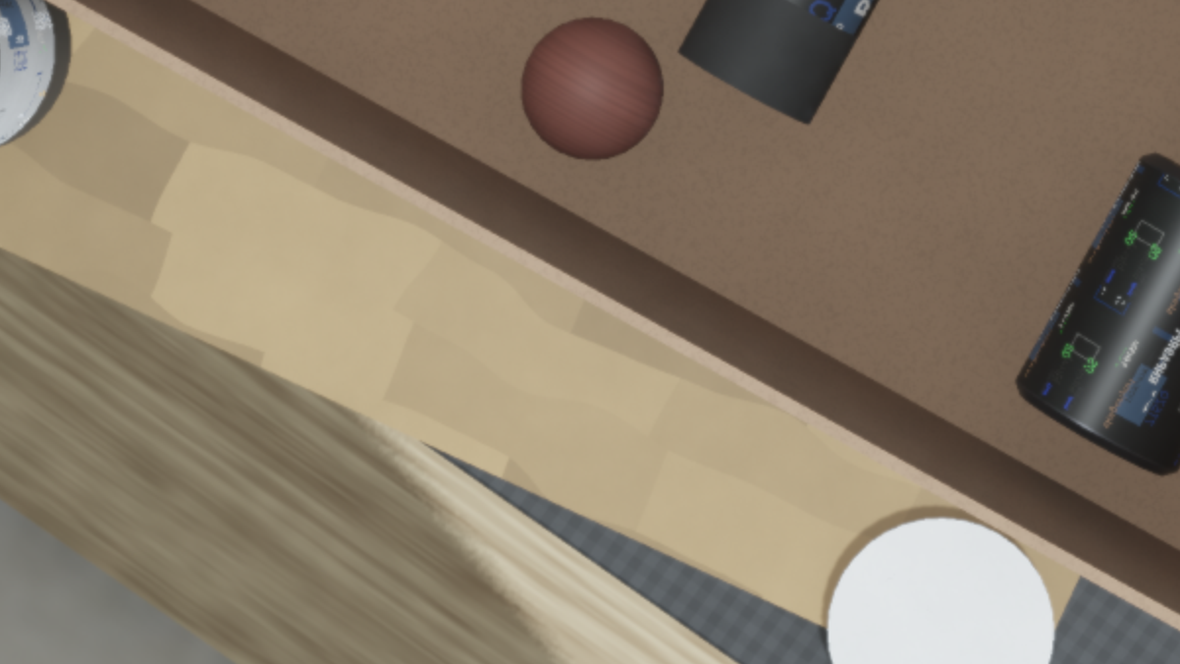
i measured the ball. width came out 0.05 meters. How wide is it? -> 0.05 meters.
